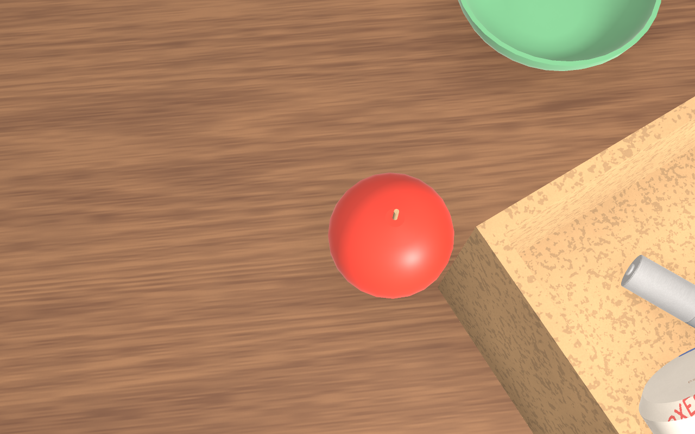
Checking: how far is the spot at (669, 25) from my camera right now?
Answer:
456 millimeters
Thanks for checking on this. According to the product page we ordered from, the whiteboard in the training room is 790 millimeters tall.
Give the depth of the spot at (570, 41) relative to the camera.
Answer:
447 millimeters
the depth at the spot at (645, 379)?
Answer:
381 millimeters
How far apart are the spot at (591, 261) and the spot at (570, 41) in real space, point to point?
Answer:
148 millimeters
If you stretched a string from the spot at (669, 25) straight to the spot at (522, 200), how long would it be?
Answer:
250 millimeters
